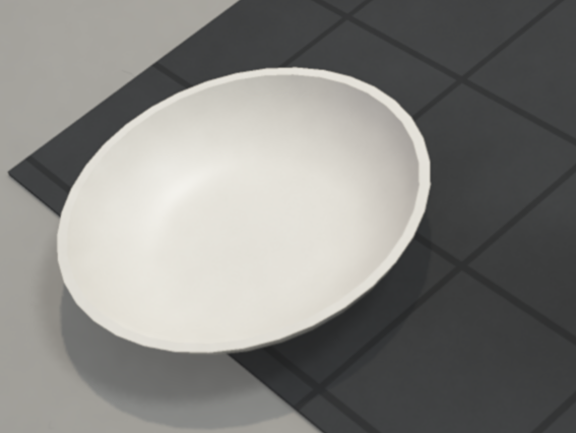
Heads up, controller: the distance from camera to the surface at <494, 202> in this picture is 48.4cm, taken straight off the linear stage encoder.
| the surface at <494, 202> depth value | 48.4cm |
